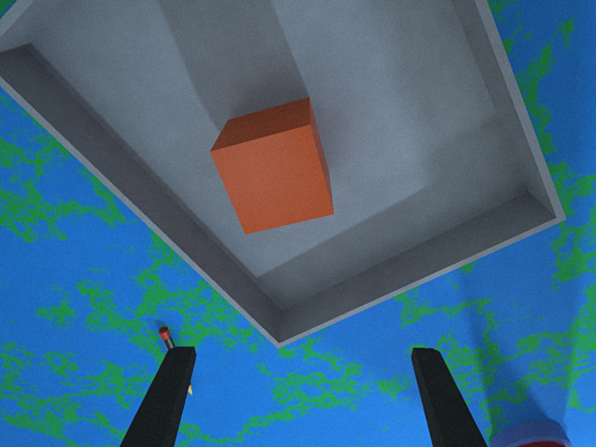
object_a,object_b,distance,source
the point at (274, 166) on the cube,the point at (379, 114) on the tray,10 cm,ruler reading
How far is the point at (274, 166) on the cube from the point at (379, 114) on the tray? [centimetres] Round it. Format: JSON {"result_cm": 10}
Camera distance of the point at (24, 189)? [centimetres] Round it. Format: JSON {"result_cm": 33}
